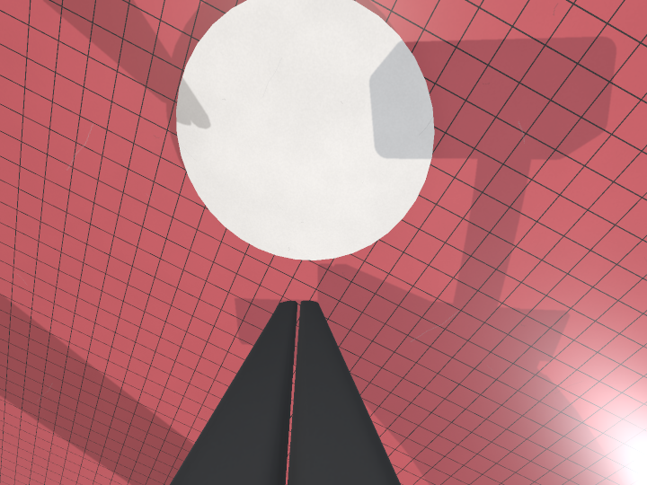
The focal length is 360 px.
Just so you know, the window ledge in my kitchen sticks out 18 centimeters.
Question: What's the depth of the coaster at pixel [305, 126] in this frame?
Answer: around 13 centimeters

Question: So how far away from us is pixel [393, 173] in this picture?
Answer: around 13 centimeters

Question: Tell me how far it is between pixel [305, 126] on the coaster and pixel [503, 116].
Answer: around 7 centimeters

